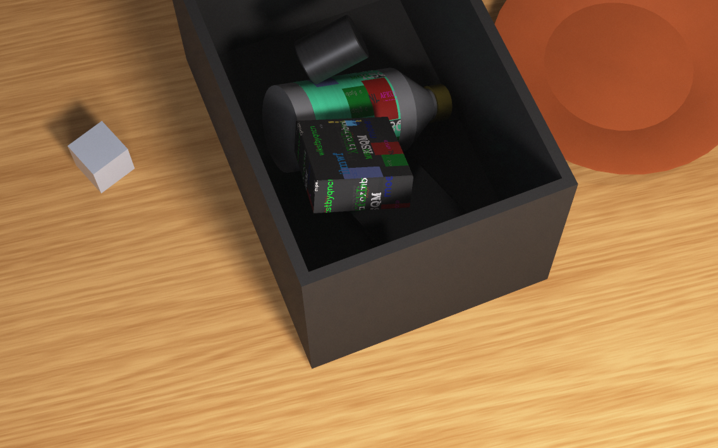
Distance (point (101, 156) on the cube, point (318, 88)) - 19 cm.
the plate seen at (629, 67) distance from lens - 113 cm.
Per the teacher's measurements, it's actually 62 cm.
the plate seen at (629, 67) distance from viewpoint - 62 cm.
